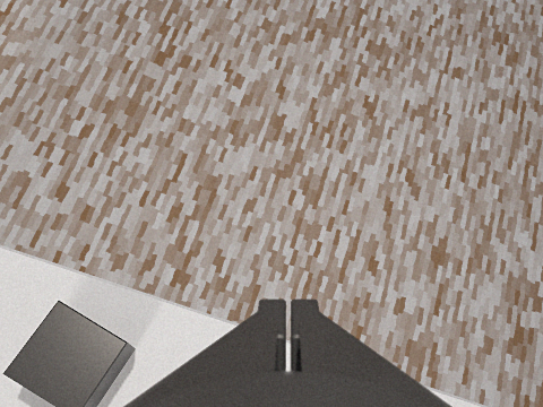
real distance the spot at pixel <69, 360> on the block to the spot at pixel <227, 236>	767 mm
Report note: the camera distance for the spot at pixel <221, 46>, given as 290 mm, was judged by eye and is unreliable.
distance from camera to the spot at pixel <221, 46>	1206 mm
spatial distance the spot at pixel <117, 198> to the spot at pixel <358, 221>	478 mm
